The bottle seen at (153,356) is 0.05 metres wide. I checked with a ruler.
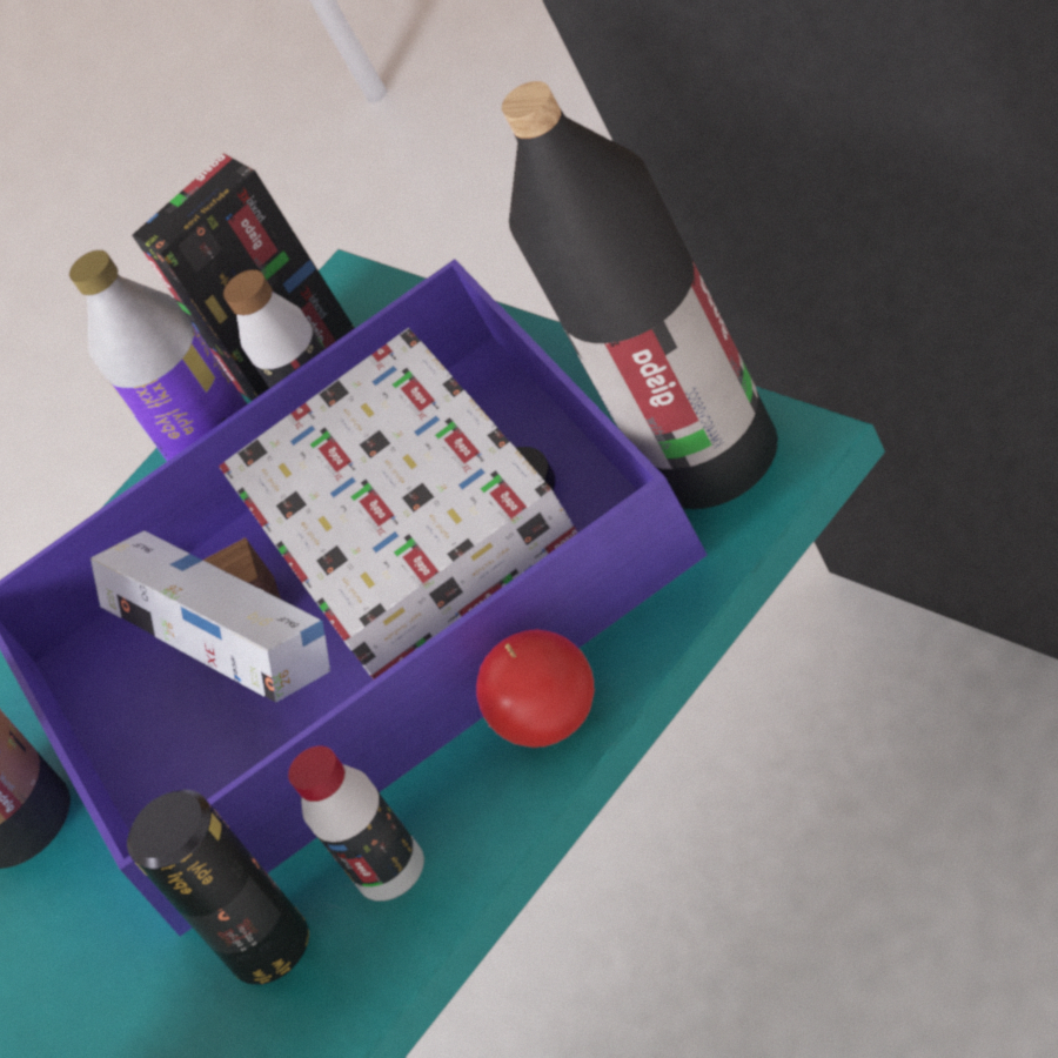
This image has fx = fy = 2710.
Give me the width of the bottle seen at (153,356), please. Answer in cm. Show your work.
Physical size ~ 5.0 cm (your figure)
There's nothing to calculate: the width is 5.0 cm.
